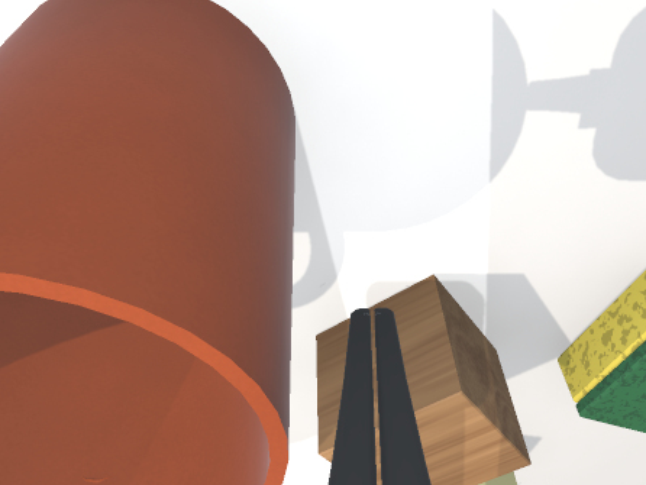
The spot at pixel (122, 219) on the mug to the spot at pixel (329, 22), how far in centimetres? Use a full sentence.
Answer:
The 3D distance between the spot at pixel (122, 219) on the mug and the spot at pixel (329, 22) comes to 9.8 centimeters.
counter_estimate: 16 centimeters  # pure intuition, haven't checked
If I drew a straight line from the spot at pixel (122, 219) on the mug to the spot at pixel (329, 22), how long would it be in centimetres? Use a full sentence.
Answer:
Taking depth into account, the spot at pixel (122, 219) on the mug and the spot at pixel (329, 22) are 9.8 centimeters apart.
